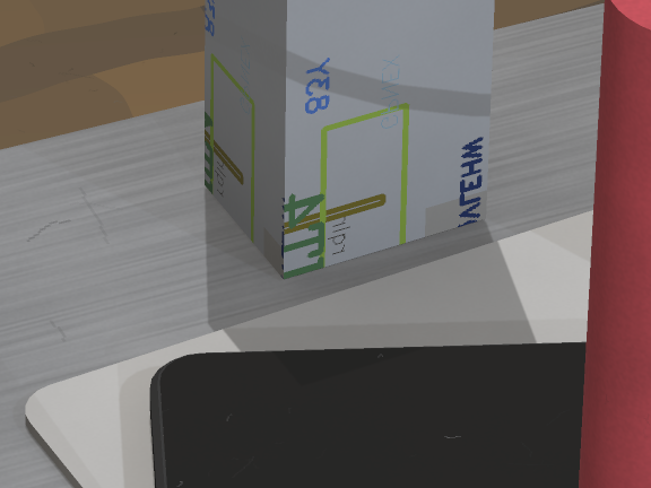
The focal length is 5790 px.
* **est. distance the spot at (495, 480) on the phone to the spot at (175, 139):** 0.14 m.
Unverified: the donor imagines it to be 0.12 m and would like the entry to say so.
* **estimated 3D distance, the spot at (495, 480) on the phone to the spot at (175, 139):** 0.14 m.
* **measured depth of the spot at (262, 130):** 1.17 m.
